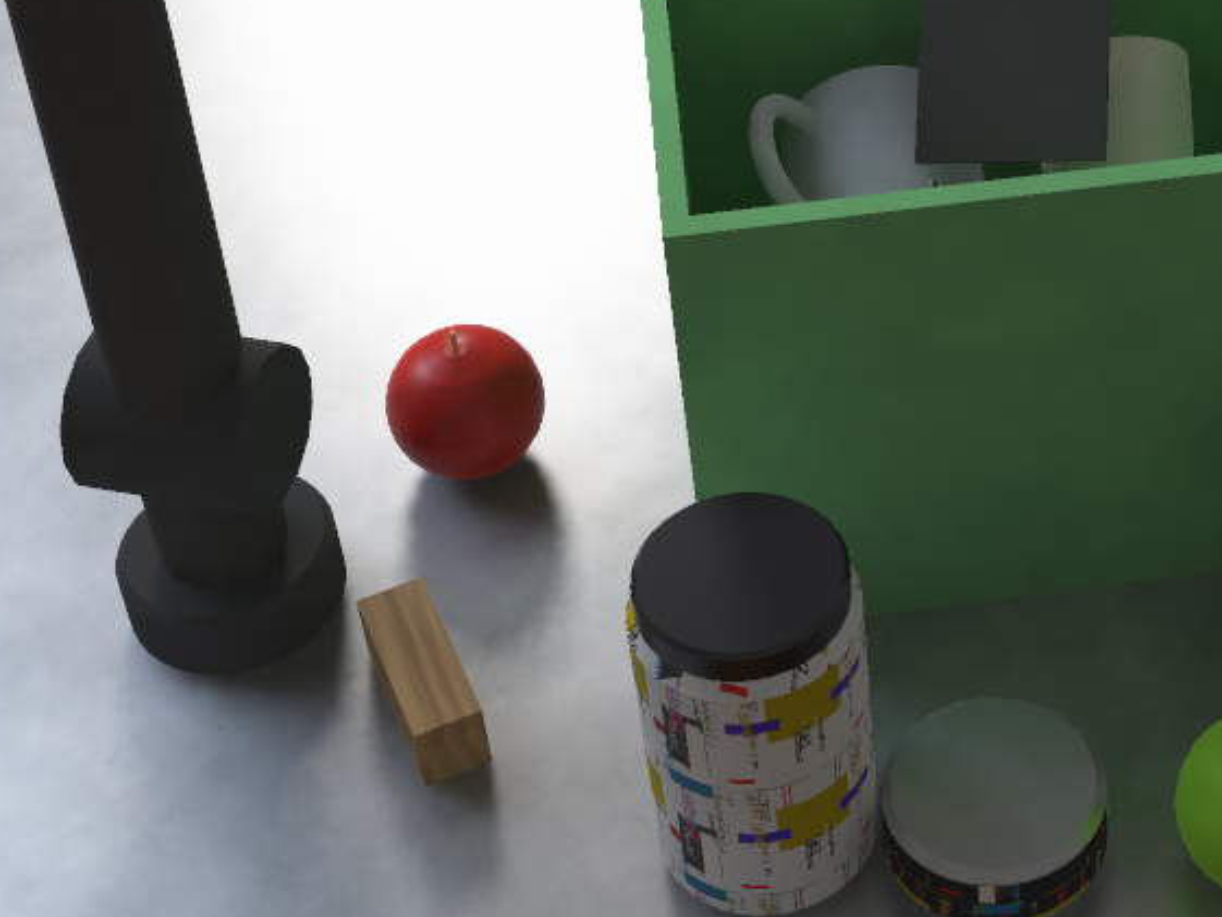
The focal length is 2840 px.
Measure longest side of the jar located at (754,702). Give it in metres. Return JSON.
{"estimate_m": 0.162}
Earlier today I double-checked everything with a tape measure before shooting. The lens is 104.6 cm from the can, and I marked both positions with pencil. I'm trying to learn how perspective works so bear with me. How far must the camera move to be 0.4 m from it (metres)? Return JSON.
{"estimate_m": 0.646}
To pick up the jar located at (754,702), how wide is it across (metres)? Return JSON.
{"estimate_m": 0.079}
